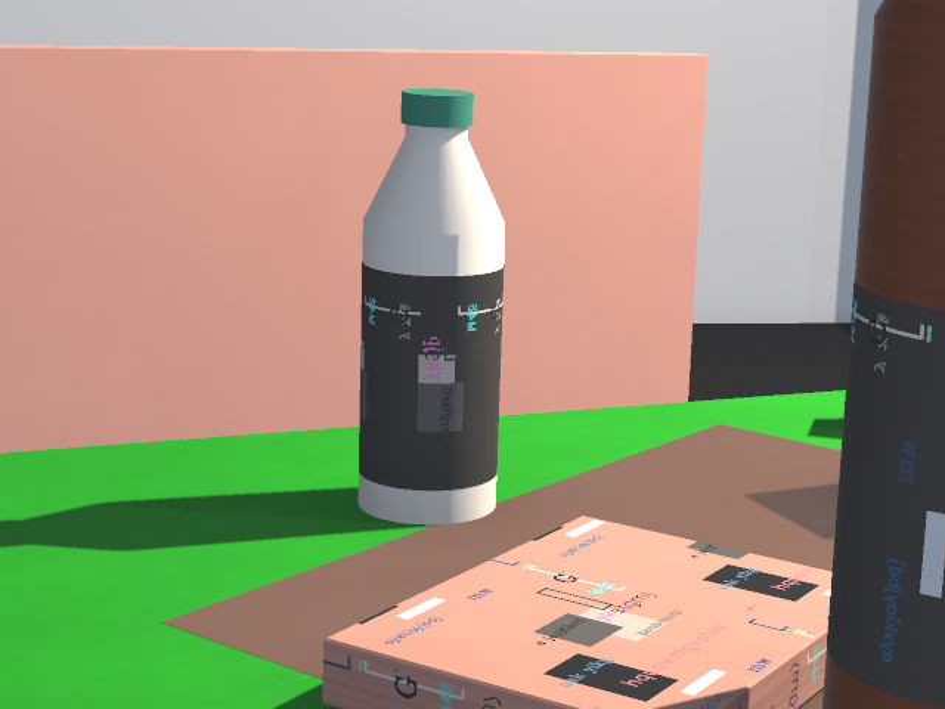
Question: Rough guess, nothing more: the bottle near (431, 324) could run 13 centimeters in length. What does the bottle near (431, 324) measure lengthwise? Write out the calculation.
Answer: Depth ~ 80.9 cm
Endpoints: (427, 524), (436, 89)
Apparent span = sqrt((436 - 427)**2 + (524 - 89)**2) = 435 px
Focal length ~ 1940 px
Physical span = depth * apparent span / focal length = 80.9 * 435 / 1940 = 18.1 cm
